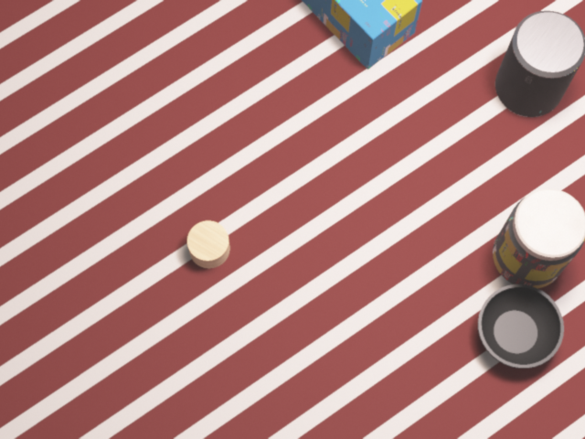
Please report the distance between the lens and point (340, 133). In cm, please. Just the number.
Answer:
129.5
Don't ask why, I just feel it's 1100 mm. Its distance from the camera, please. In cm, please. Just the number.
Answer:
129.5
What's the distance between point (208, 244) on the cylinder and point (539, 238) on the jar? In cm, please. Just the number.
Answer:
32.9
